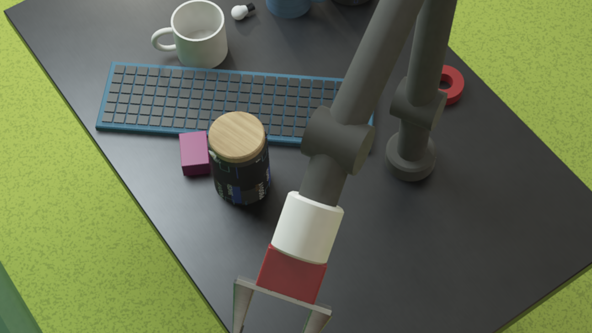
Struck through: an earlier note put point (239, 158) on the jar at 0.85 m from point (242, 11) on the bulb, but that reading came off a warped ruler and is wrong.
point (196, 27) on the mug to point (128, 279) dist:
0.683 m
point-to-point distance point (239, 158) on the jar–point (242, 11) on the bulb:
0.379 m
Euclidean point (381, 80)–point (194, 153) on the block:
0.505 m
